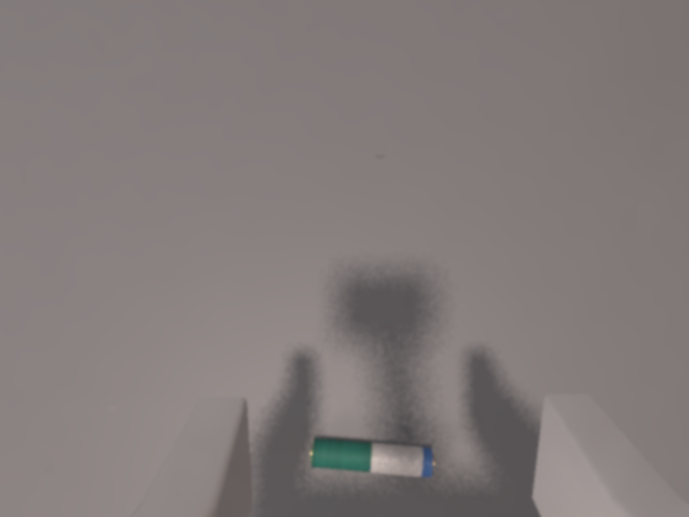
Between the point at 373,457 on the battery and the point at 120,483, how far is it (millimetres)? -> It's about 94 millimeters.
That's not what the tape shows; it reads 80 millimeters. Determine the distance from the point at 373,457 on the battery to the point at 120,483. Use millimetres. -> 80 millimeters
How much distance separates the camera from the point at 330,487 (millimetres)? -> 188 millimeters.
